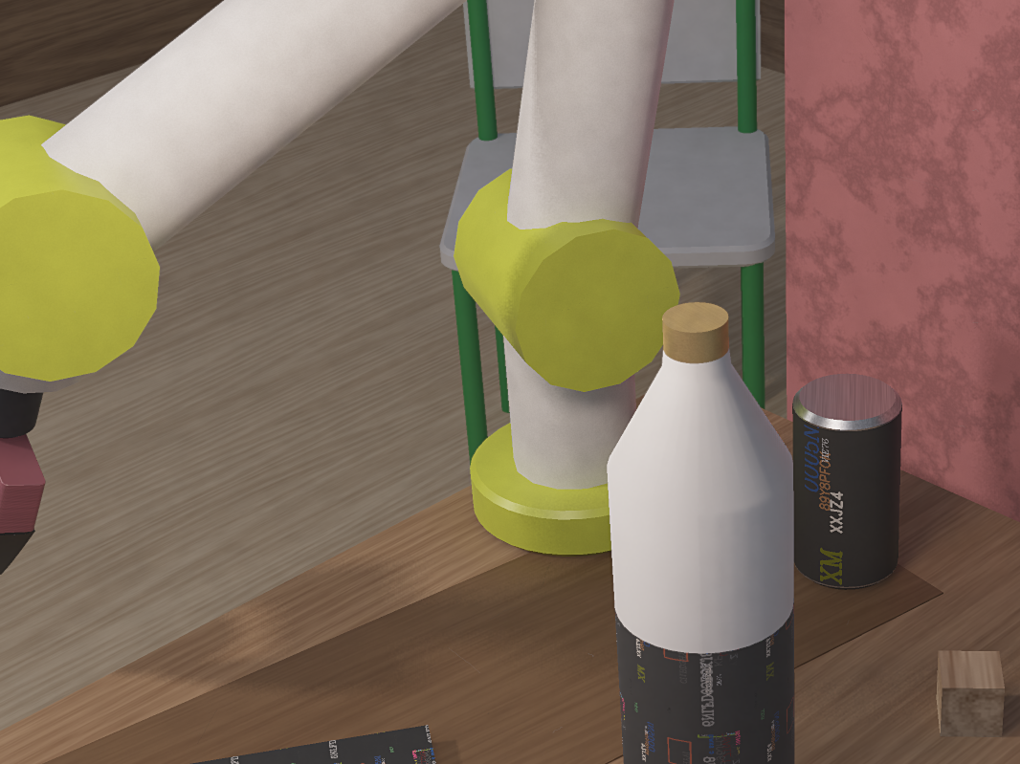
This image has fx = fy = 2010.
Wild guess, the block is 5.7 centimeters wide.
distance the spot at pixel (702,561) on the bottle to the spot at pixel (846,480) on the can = 30.4 centimeters
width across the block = 3.7 centimeters
